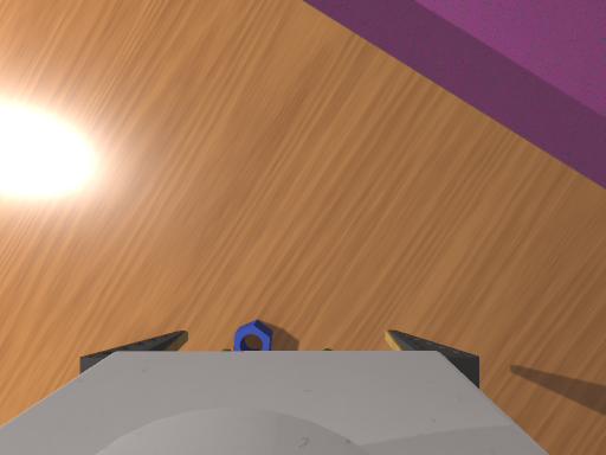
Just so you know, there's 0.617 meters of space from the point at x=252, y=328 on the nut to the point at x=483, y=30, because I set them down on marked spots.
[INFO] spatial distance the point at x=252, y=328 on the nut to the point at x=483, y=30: 0.617 meters
